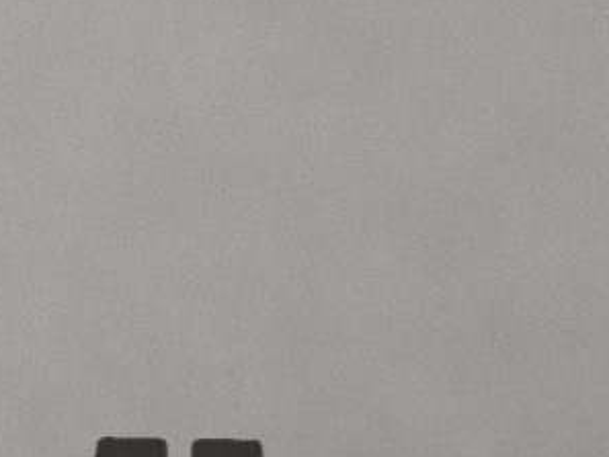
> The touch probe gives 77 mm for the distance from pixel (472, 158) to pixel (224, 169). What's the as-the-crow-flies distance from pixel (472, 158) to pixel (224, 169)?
77 mm
